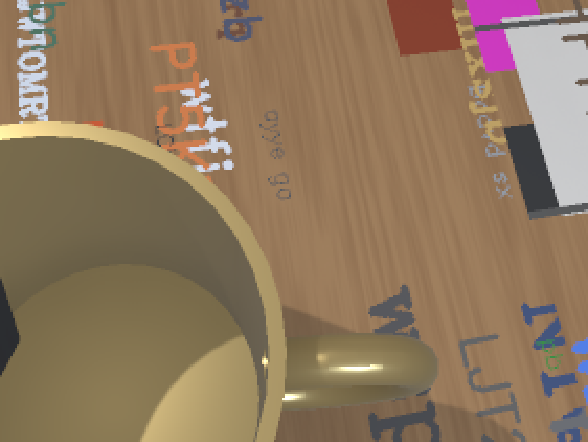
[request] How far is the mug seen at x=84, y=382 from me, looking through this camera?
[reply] 229 millimetres.
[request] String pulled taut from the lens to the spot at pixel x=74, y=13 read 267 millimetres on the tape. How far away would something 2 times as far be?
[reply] 534 millimetres.
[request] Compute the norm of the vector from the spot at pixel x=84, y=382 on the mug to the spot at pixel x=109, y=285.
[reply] 28 millimetres.
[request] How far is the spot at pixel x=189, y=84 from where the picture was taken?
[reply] 262 millimetres.
